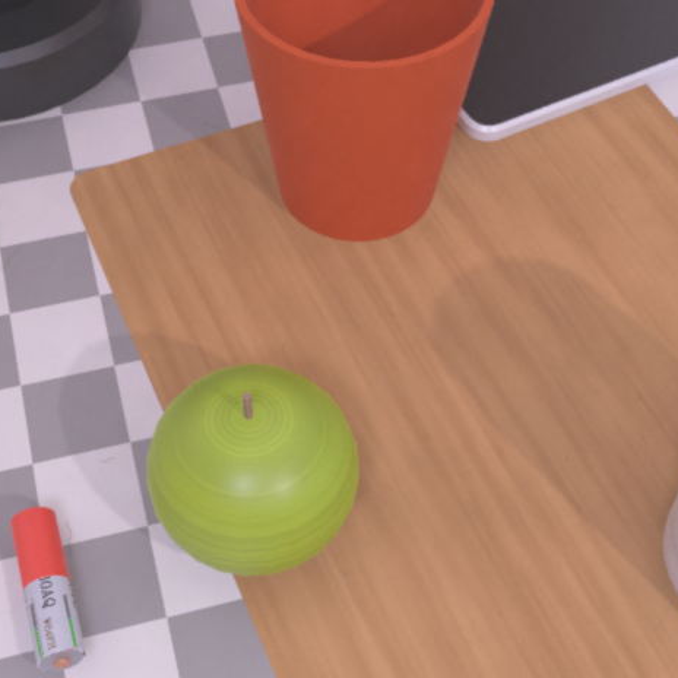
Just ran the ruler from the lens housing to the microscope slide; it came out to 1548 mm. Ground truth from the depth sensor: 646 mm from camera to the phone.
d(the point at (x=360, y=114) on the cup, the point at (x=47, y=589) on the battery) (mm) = 221
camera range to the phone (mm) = 646
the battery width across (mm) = 17
